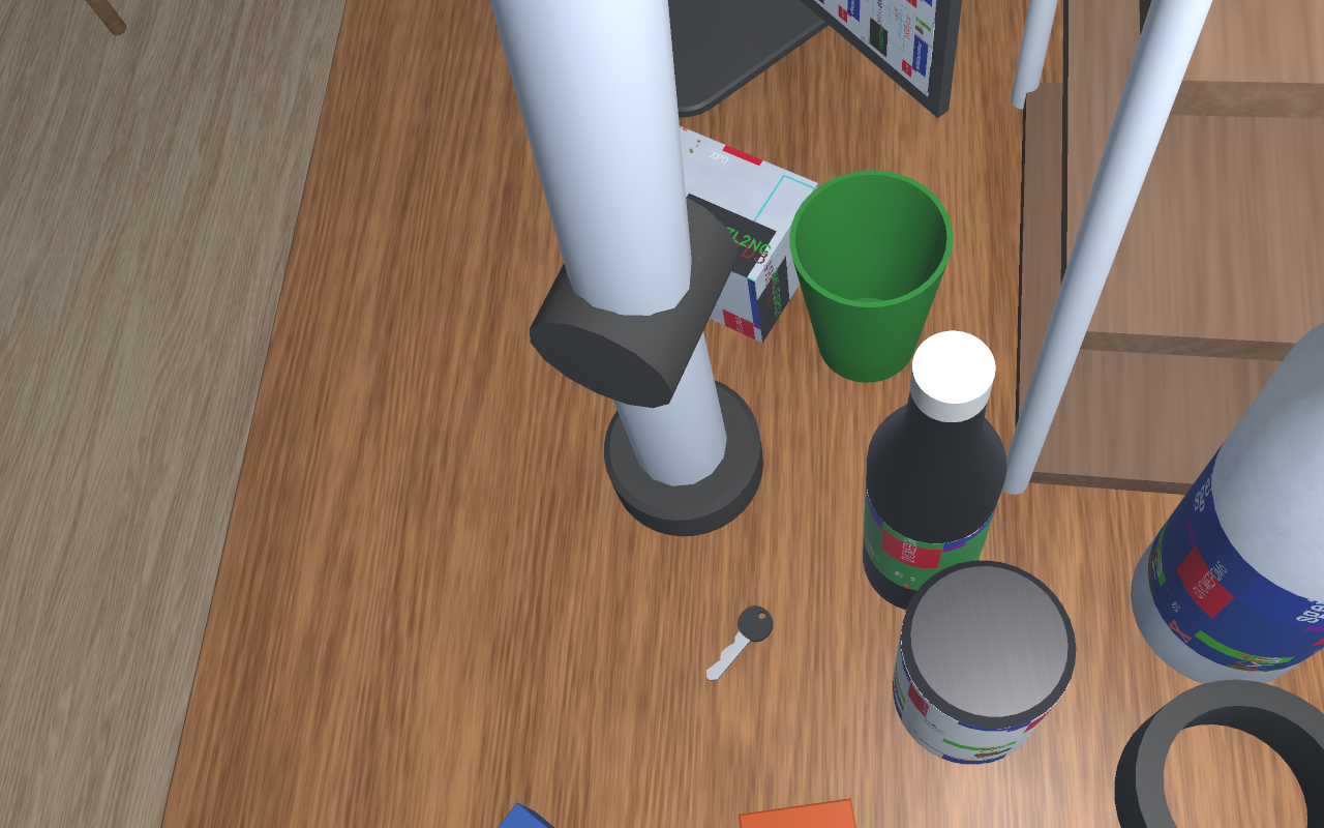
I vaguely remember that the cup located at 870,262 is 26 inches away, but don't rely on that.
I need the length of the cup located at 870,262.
Roughly 4.5 inches
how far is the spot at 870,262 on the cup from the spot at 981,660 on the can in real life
Roughly 10.2 inches
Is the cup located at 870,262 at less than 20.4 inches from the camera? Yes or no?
No
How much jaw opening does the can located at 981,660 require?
Roughly 2.8 inches
